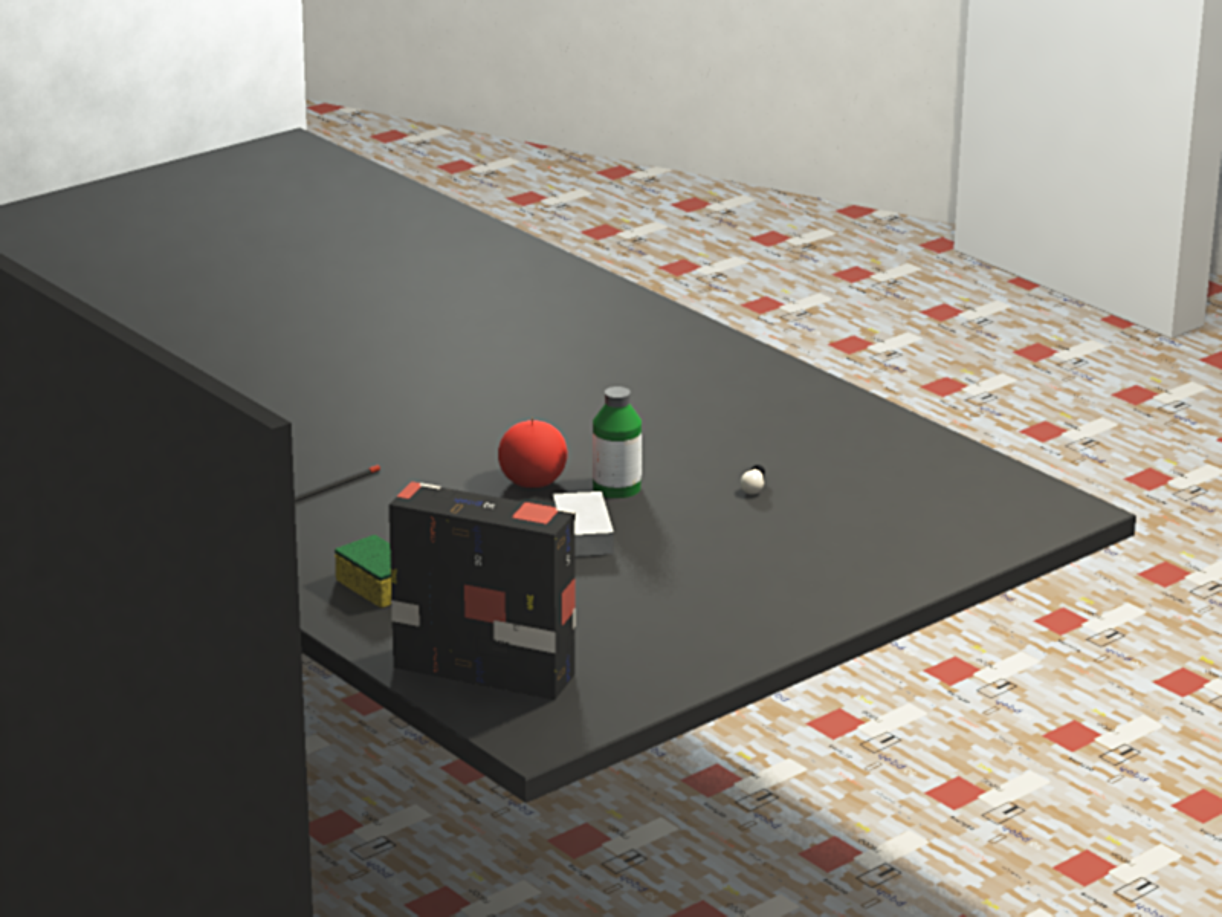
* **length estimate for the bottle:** 13 cm
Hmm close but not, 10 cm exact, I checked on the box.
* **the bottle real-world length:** 10 cm
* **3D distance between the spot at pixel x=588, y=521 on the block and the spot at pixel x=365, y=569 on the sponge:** 21 cm
